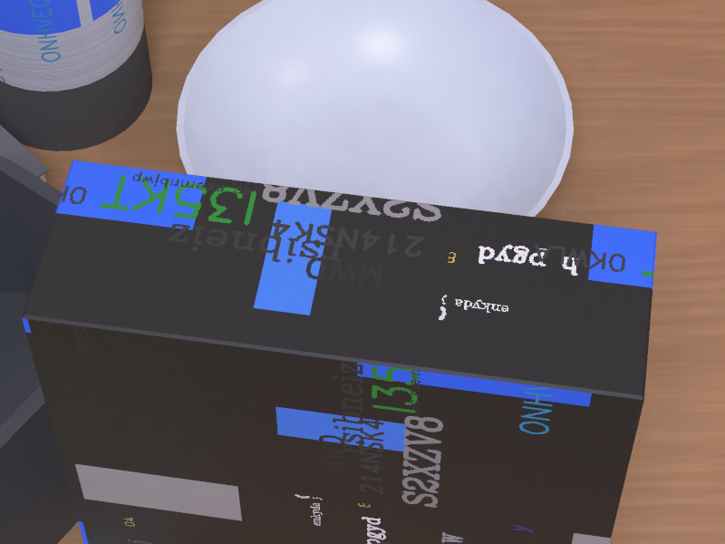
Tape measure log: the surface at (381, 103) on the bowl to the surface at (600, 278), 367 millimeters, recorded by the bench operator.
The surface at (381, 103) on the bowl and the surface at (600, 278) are 367 millimeters apart.
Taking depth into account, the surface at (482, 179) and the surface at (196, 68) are 152 millimeters apart.
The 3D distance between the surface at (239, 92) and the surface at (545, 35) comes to 171 millimeters.
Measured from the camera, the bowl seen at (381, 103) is 929 millimeters away.
